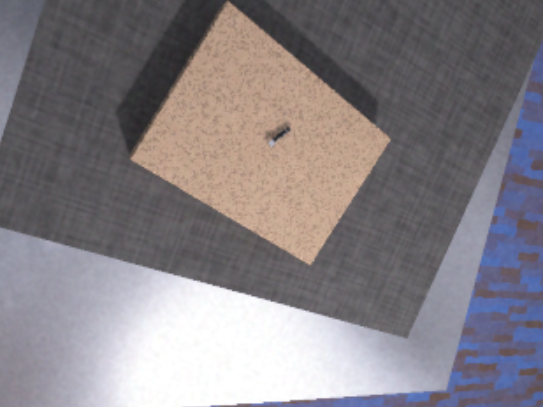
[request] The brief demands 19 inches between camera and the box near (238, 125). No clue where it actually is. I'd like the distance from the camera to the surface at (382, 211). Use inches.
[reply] 17.1
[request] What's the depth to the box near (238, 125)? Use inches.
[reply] 13.8
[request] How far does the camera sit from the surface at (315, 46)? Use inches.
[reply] 15.3
